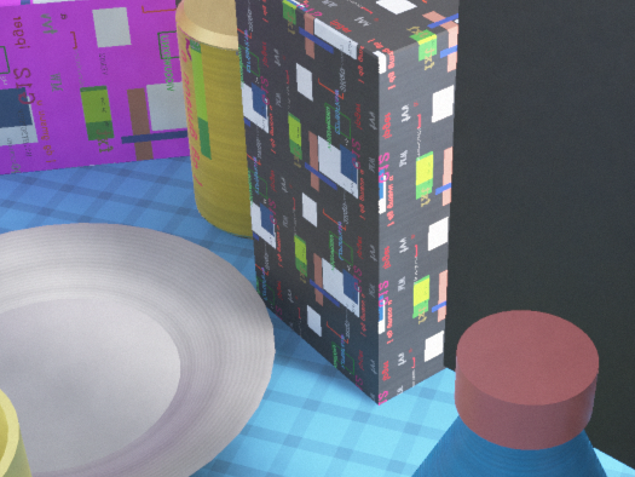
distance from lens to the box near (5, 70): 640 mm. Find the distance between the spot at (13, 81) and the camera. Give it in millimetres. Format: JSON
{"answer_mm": 644}
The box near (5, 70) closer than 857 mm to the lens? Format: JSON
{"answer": true}
